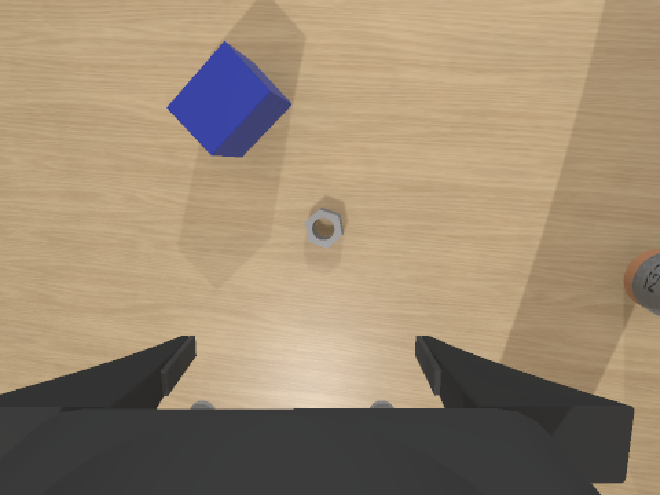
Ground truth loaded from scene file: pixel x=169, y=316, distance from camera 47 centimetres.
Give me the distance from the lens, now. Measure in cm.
47 centimetres

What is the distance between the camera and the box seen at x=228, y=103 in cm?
34 centimetres

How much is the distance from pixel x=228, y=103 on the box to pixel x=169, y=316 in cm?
24 centimetres

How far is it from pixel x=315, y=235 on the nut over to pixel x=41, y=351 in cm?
35 centimetres

